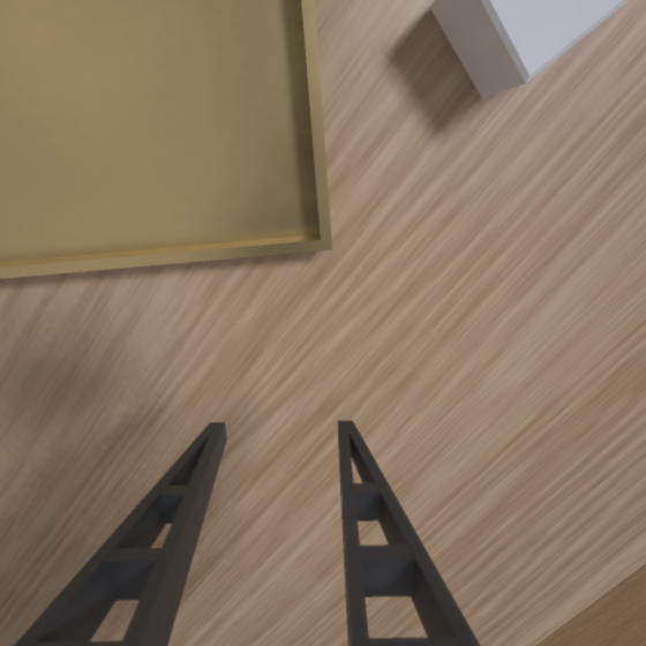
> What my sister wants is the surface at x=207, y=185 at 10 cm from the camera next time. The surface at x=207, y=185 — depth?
13.2 cm
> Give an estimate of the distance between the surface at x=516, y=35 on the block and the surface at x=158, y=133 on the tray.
9.8 cm
